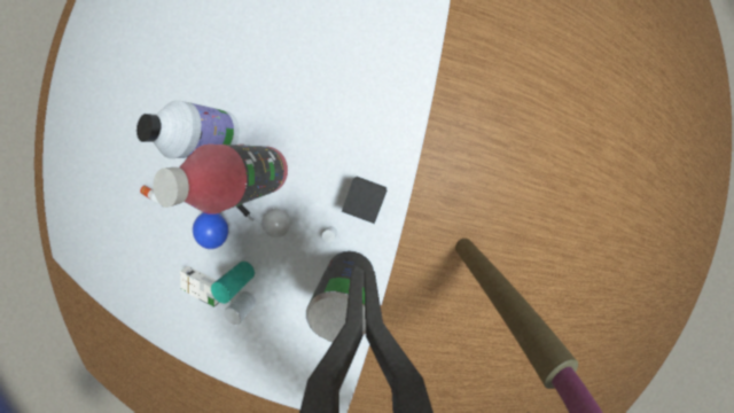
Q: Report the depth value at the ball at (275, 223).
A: The ball at (275, 223) has a depth from the camera of 0.316 m.
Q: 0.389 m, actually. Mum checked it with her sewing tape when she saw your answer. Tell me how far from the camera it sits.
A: The ball at (275, 223) has a depth from the camera of 0.389 m.
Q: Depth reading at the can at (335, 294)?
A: The depth of the can at (335, 294) is 0.294 m.
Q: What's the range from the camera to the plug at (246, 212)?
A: Along the camera's viewing axis, the plug at (246, 212) is 0.427 m out.
